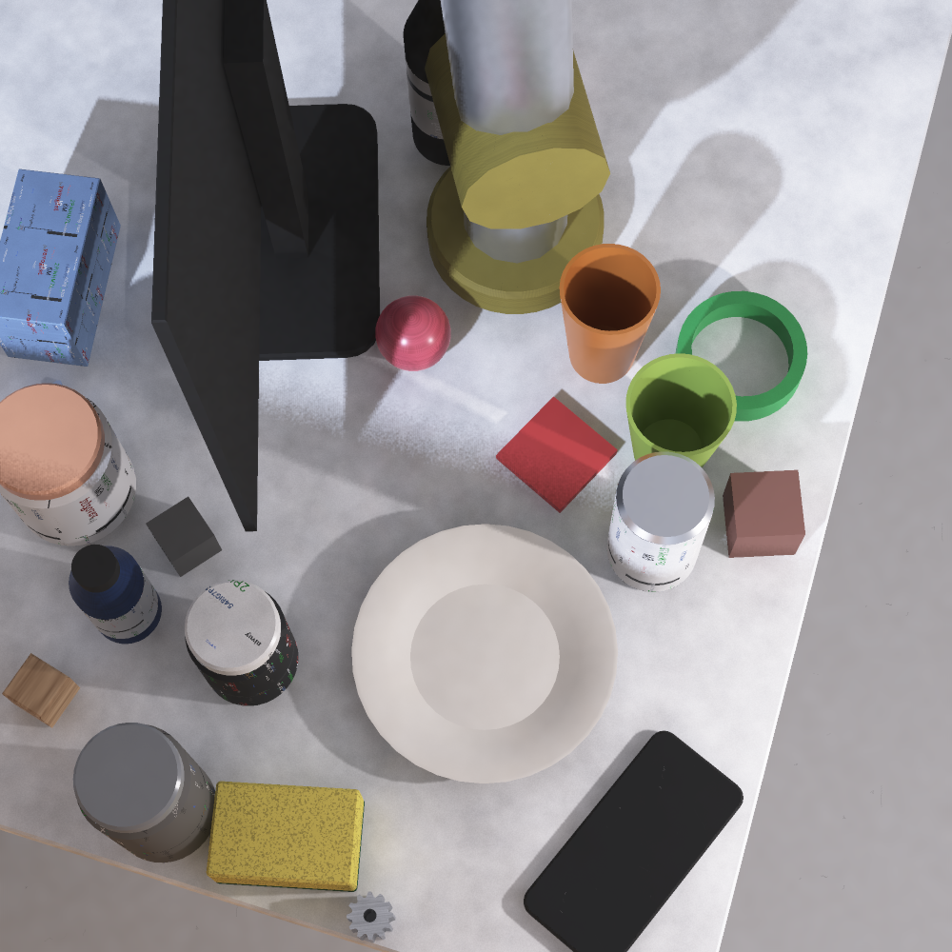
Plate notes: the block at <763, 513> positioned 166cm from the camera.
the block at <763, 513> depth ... 166cm
